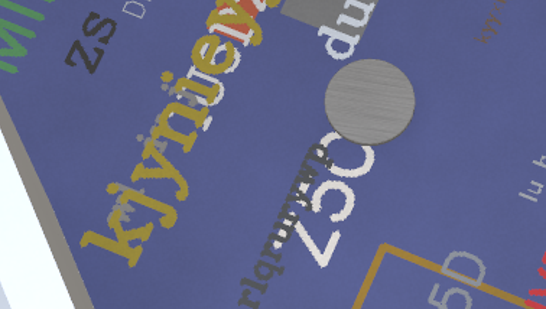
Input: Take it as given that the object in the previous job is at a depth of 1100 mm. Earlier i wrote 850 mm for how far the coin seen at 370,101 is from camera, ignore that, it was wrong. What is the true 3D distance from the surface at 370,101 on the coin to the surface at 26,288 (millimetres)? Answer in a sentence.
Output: A string stretched from the surface at 370,101 on the coin to the surface at 26,288 would measure 250 mm.
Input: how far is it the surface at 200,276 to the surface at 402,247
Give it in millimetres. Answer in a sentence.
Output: The surface at 200,276 and the surface at 402,247 are 52 mm apart.
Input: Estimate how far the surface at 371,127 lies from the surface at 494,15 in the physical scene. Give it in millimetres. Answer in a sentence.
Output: The straight-line distance between the surface at 494,15 and the surface at 371,127 is 46 mm.
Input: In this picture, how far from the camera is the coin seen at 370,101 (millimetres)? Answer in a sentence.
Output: The distance from the camera to the coin seen at 370,101 is 632 mm.
